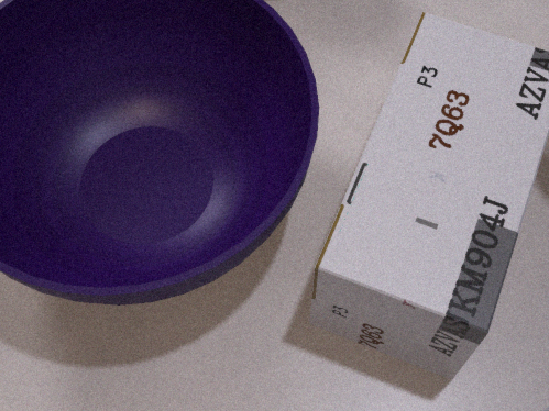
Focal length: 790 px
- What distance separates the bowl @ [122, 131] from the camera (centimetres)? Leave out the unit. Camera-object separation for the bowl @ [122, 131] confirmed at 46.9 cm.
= 46.9
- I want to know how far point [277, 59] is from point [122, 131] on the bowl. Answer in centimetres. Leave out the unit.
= 10.8
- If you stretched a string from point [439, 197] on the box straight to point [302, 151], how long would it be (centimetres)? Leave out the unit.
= 7.6
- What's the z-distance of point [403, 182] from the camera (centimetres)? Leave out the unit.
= 36.4
